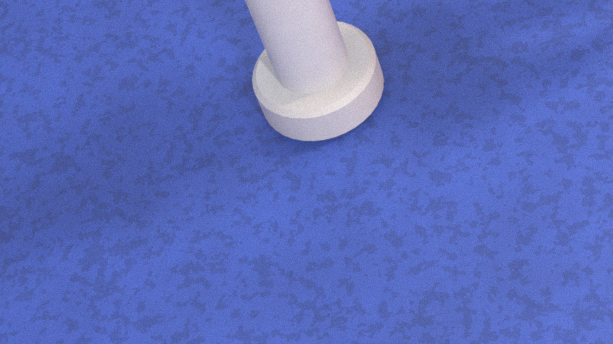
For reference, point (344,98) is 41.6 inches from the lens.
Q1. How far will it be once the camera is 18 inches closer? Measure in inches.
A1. That would be 23.6 inches.

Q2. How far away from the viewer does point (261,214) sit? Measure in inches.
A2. 41.6 inches from the camera.

